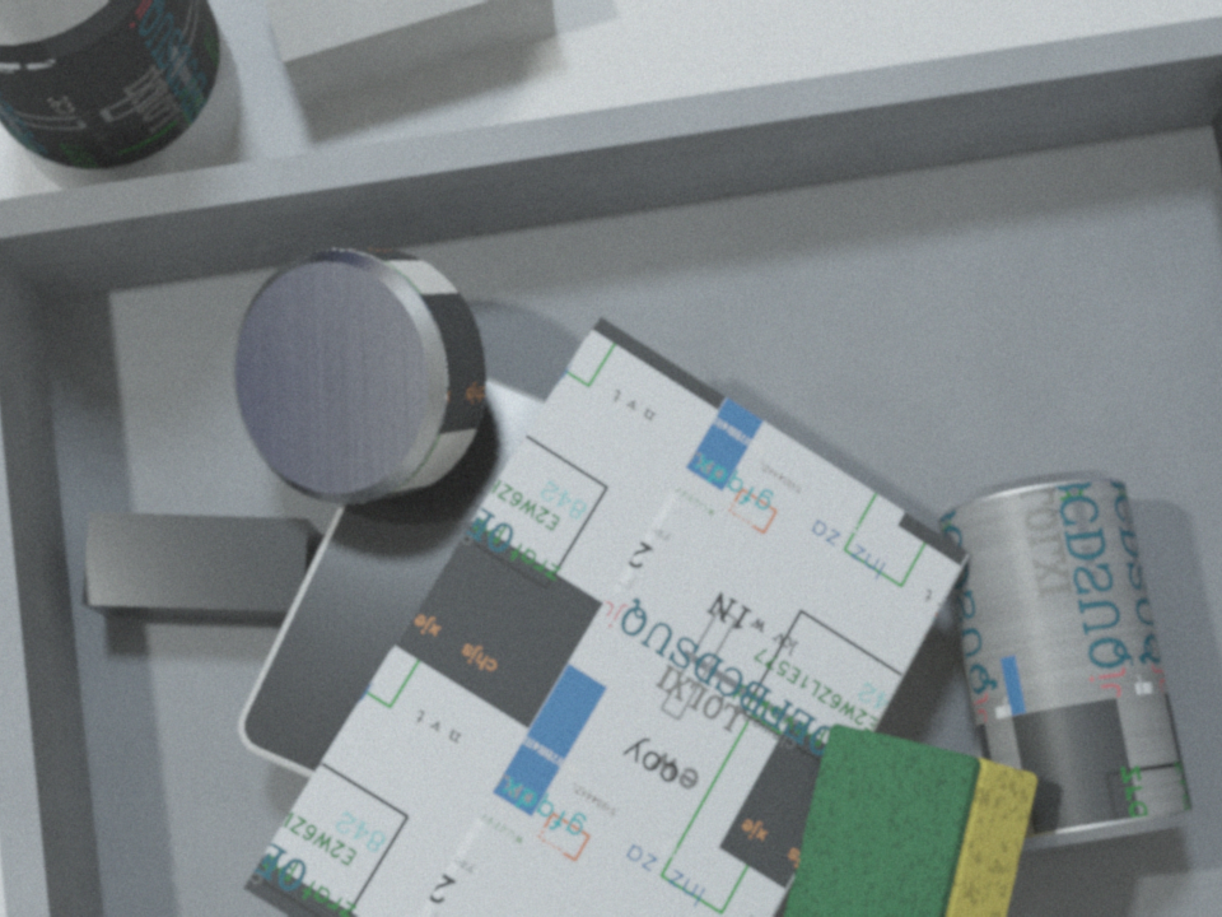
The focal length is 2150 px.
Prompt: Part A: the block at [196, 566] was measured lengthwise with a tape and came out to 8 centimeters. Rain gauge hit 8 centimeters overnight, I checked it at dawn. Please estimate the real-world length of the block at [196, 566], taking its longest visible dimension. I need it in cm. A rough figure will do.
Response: 8

